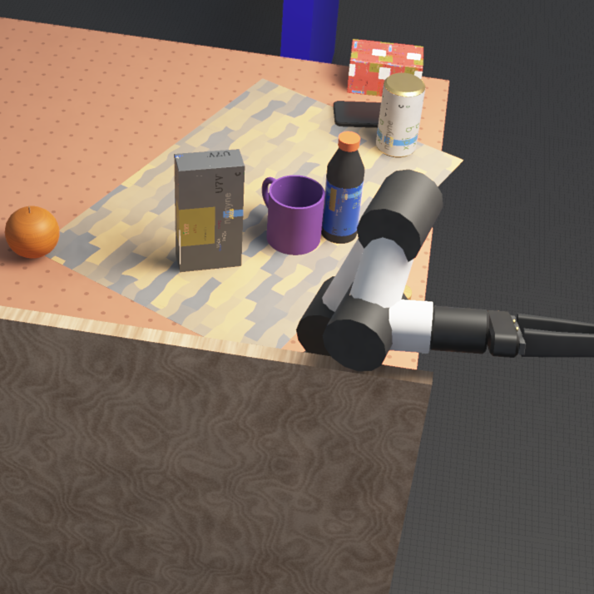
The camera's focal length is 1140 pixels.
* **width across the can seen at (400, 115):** 0.06 m
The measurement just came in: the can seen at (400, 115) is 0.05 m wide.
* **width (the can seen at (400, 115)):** 0.05 m
